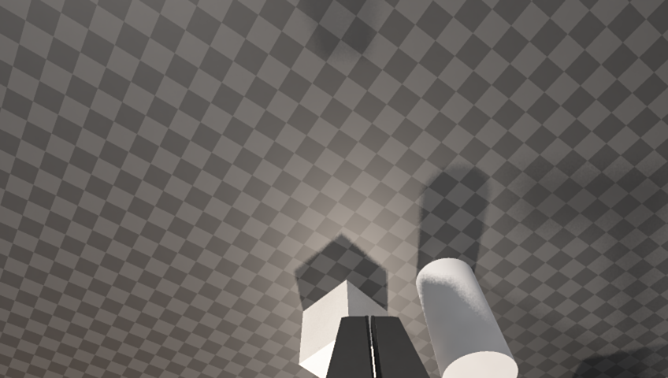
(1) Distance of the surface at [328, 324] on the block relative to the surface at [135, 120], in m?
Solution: roughly 0.128 m
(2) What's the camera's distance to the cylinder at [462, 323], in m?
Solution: roughly 0.165 m
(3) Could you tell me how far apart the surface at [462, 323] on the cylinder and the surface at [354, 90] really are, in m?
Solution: roughly 0.107 m
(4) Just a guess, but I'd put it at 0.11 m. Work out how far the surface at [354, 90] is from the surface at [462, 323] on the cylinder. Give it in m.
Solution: roughly 0.107 m
